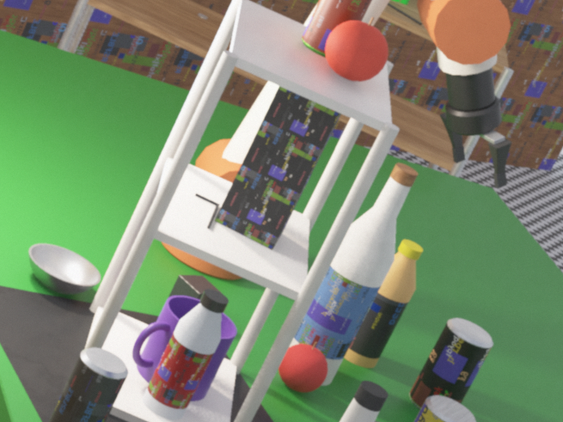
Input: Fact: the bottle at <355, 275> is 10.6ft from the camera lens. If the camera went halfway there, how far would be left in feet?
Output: 5.3ft
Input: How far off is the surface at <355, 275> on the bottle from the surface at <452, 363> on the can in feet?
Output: 0.9ft
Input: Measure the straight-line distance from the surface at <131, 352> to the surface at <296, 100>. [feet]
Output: 1.5ft
